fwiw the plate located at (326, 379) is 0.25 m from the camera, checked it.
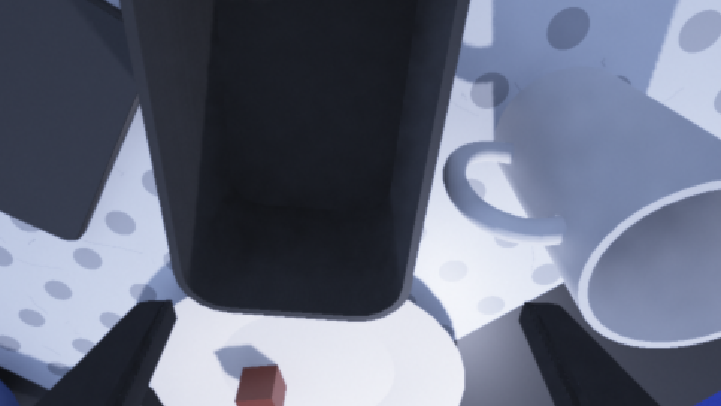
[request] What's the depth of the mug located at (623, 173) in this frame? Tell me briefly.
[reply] That's 0.1 m.
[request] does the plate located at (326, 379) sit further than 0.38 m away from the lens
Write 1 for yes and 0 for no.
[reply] 0
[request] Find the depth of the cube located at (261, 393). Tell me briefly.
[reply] Depth: 0.23 m.
